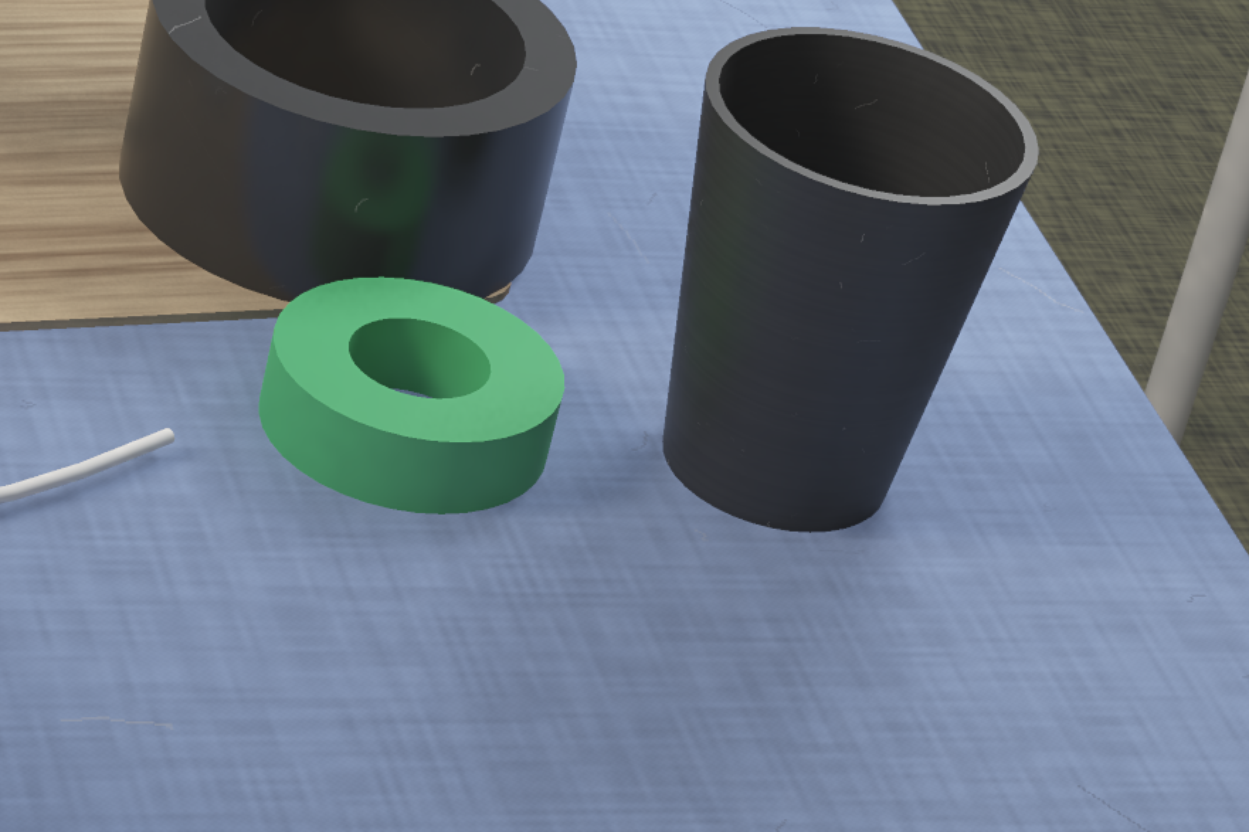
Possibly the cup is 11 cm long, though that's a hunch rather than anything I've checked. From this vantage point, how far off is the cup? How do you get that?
True size ≈ 11.1 cm
Endpoints: (699, 496), (904, 44)
Size in pixels = sqrt((904 - 699)^2 + (496 - 44)^2) = 496 px
Focal length ≈ 4730 px
Distance = focal length * true size / size in pixels = 4730 * 11.1 / 496 = 105.9 cm
